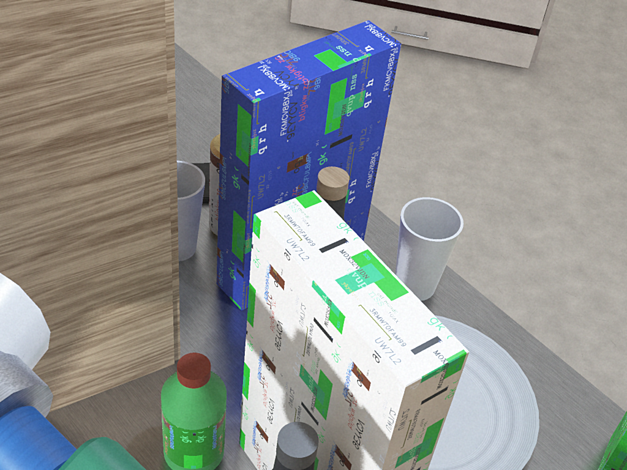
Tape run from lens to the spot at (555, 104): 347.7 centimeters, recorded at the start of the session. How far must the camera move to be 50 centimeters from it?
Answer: 297.7 centimeters
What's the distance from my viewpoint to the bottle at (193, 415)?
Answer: 105.4 centimeters
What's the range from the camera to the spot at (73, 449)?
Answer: 75.7 centimeters
